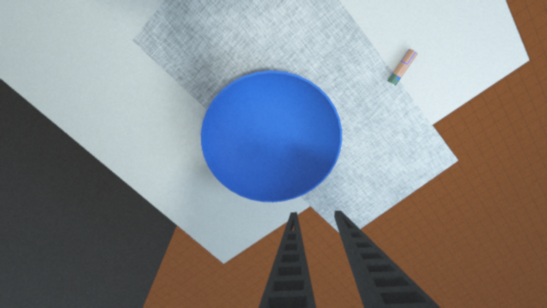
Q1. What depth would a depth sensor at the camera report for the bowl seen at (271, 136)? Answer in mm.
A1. 450

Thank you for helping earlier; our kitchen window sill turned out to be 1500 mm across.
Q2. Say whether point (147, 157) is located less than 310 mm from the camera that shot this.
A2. no

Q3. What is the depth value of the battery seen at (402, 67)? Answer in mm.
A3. 403

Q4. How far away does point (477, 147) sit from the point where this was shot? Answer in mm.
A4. 1167

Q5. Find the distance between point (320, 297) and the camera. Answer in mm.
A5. 1494

